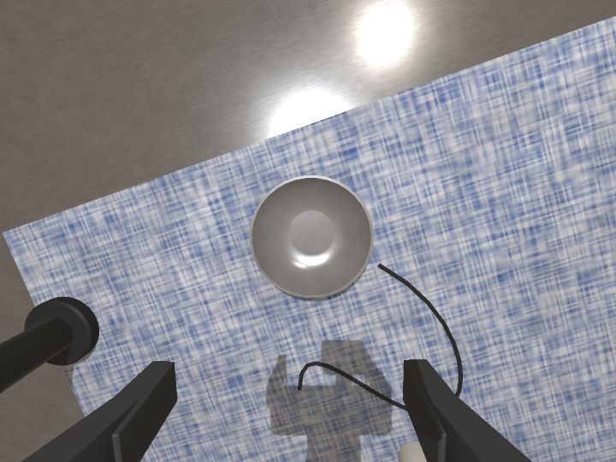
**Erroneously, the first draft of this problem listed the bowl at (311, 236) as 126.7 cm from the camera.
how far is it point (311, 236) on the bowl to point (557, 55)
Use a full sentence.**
The direct distance between point (311, 236) on the bowl and point (557, 55) works out to 35.9 cm.

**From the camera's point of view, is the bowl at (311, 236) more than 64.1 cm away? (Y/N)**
N

